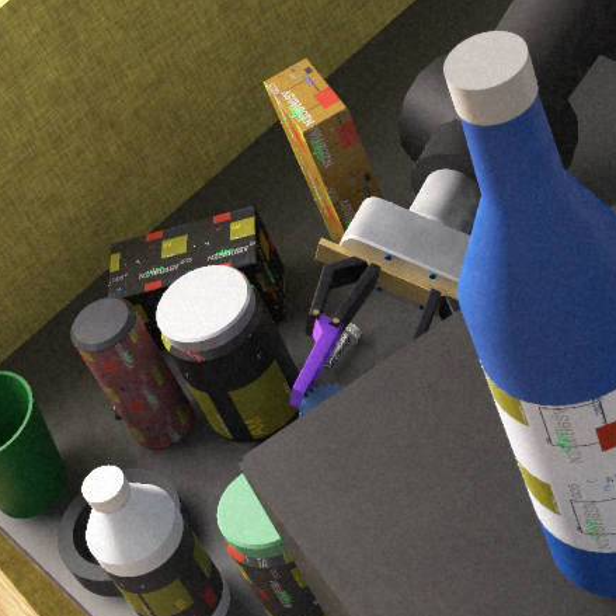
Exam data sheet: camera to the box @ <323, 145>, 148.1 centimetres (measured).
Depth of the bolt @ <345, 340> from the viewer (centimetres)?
156.1 centimetres
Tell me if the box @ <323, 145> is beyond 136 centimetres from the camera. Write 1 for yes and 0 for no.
1
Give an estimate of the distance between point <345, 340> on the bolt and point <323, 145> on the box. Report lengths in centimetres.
19.5 centimetres
